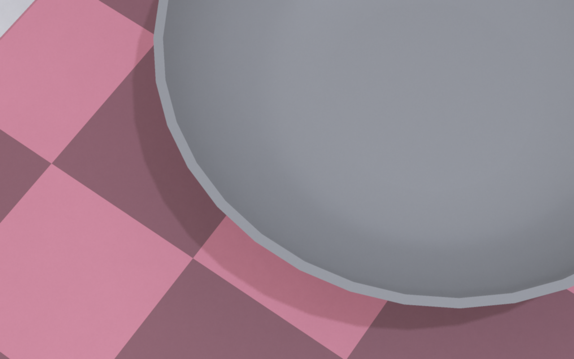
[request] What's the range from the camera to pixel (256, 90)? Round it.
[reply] 16 in
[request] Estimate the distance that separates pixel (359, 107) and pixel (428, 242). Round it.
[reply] 2 in
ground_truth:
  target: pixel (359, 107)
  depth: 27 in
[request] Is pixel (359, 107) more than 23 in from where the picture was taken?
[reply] yes
